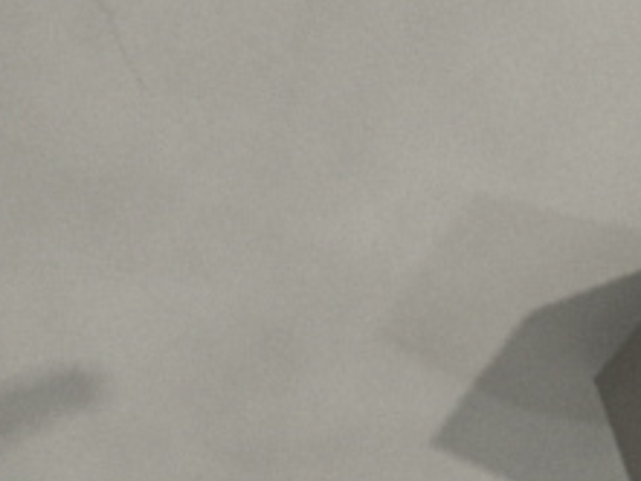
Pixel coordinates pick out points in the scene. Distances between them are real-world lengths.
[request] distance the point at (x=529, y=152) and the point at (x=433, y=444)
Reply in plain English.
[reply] As the crow flies, the point at (x=529, y=152) to the point at (x=433, y=444) is 70 mm.
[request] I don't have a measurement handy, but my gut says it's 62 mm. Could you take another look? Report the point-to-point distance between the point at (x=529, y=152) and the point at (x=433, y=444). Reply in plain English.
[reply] The direct distance between the point at (x=529, y=152) and the point at (x=433, y=444) works out to 70 mm.
